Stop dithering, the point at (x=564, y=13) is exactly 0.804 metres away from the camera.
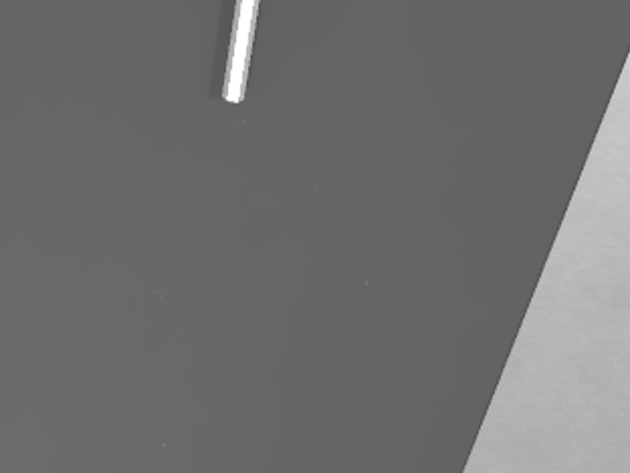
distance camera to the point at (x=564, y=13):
0.804 metres
